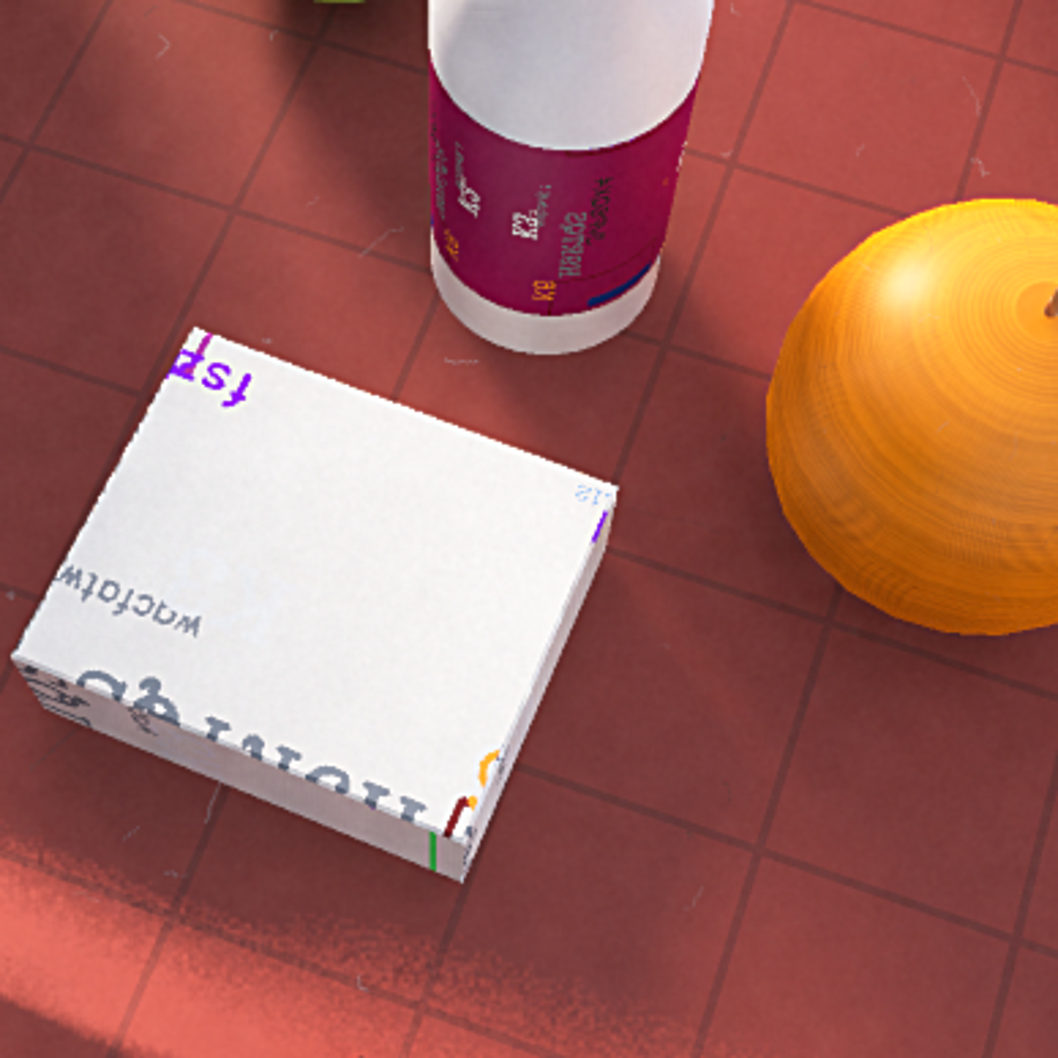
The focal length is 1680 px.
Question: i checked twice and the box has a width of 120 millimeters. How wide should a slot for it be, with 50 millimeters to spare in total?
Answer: That comes to 170 millimeters.

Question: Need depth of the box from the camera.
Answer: 410 millimeters from the camera.

